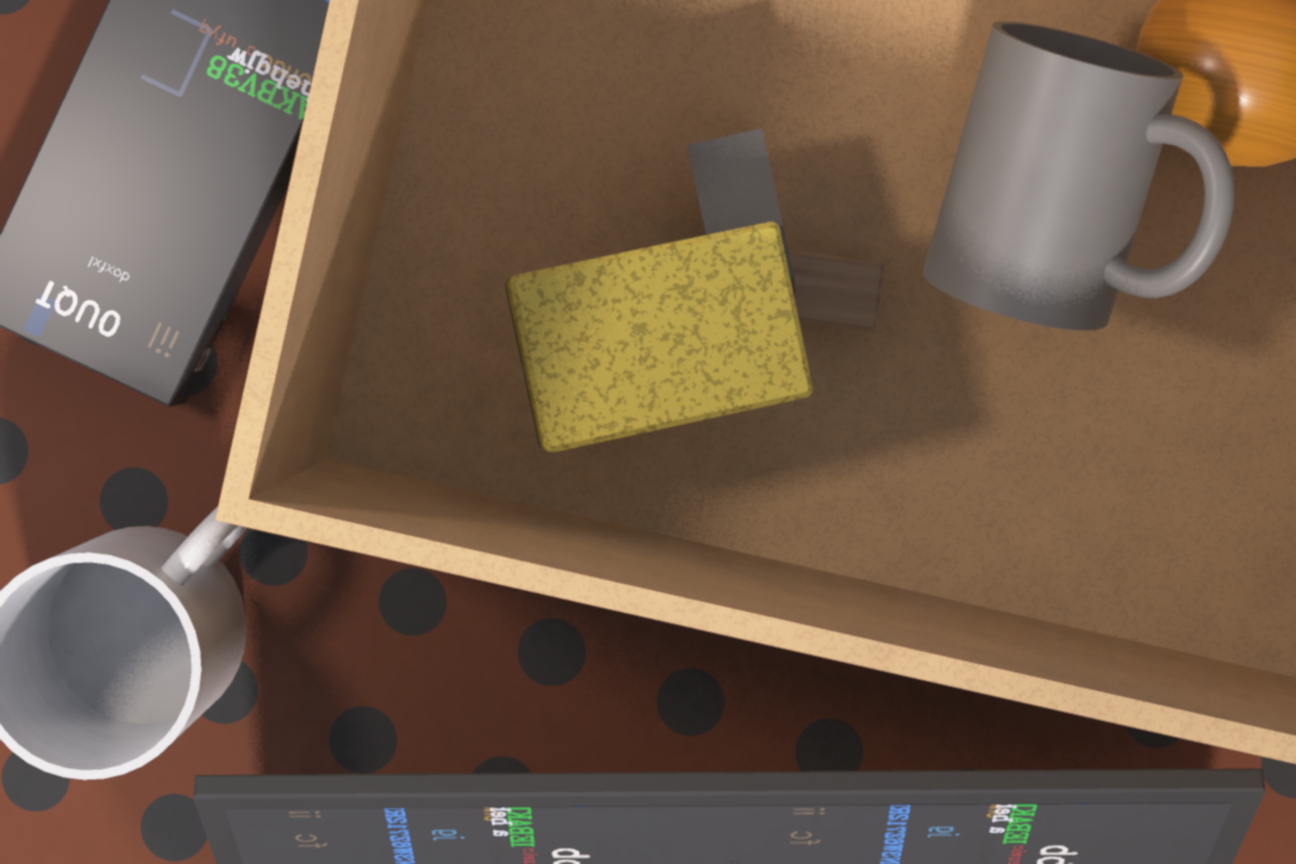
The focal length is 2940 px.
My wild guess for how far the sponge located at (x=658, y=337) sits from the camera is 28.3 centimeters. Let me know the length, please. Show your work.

Depth ~ 100.4 cm
Opposite edges: (522, 366), (795, 308)
Apparent span = sqrt((795 - 522)**2 + (366 - 308)**2) = 279 px
Physical span = depth * apparent span / focal length = 100.4 * 279 / 2940 = 9.5 cm
